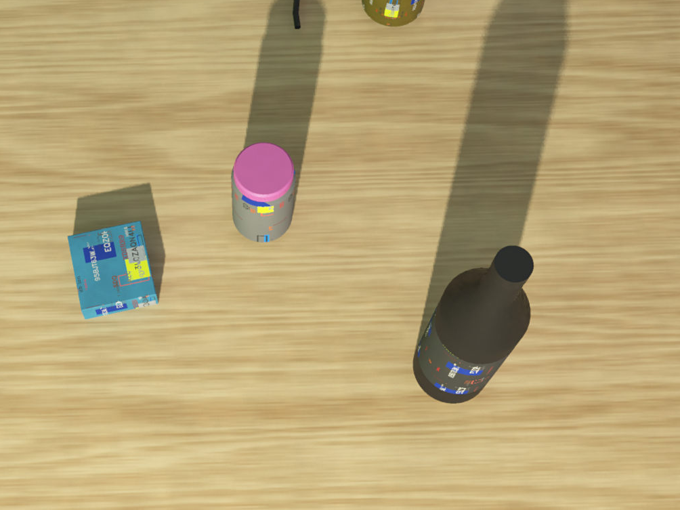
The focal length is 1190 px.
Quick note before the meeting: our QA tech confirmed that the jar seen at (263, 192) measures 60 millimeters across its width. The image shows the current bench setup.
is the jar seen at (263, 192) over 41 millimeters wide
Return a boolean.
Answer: true
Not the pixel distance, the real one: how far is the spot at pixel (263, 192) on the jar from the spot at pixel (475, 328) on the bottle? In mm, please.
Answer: 253 millimeters
